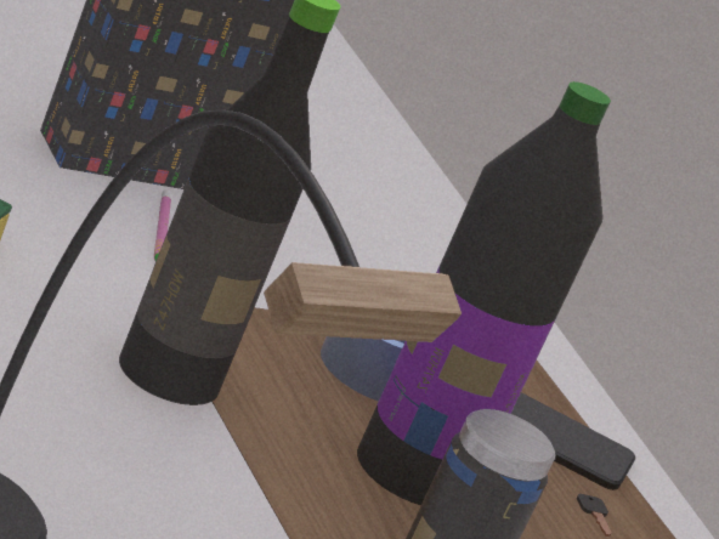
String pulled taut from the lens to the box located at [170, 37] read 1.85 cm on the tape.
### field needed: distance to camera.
That 1.85 cm doesn't fit this picture. I'd estimate 1.85 metres.

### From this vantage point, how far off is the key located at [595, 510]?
Maybe 1.69 metres.

